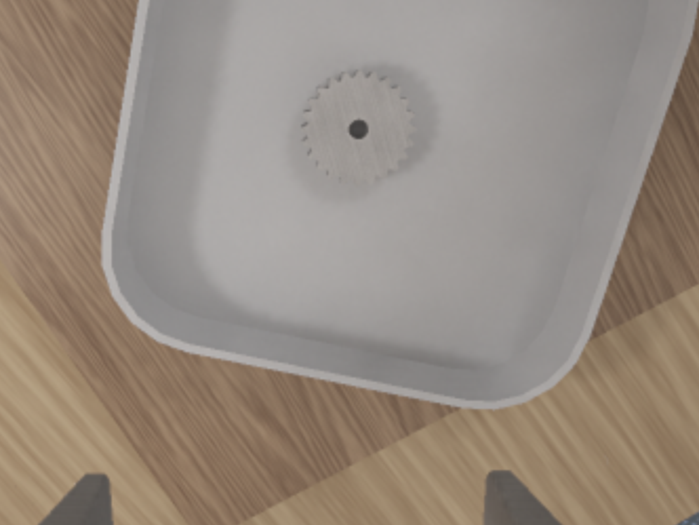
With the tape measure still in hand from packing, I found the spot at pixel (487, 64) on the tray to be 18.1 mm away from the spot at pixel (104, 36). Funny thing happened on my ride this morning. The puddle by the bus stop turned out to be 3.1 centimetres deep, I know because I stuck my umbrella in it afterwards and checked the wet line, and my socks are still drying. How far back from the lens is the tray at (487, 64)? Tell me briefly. I'd estimate 38.7 centimetres.
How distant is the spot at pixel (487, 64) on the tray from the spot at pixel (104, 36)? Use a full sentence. I think there's been a mix-up: it looks like 18.1 centimetres, not 18.1 mm.
